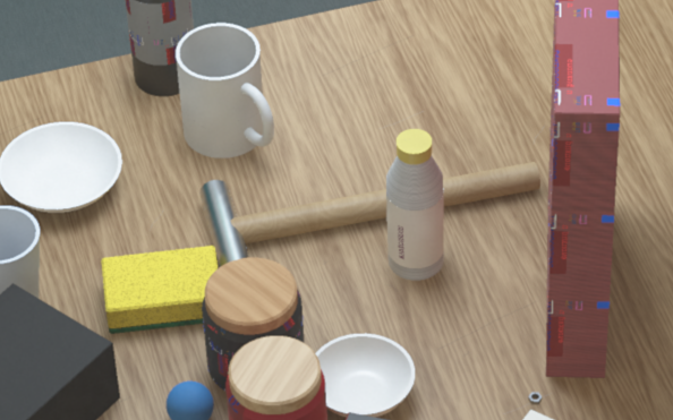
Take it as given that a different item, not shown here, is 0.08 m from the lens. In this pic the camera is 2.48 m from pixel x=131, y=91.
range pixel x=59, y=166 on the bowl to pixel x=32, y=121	0.07 m.
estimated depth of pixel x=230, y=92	2.36 m.
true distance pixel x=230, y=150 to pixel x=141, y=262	0.17 m.
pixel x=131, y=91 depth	2.48 m.
